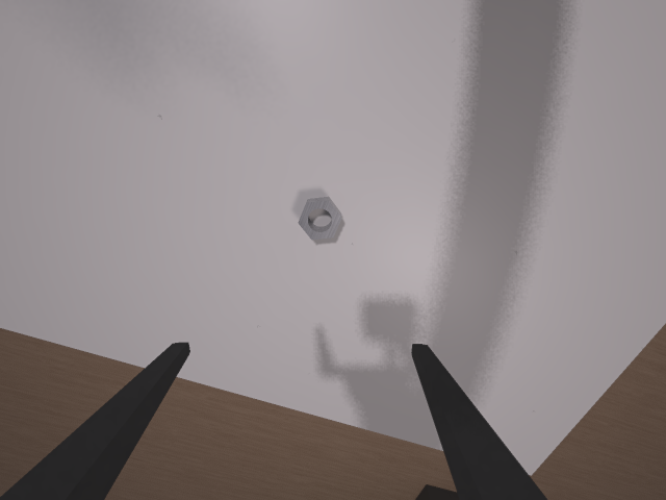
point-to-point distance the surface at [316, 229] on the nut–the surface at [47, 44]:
0.288 m
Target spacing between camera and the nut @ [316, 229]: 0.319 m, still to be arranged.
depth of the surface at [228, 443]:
1.531 m
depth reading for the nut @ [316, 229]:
0.311 m
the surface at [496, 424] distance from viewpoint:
0.423 m
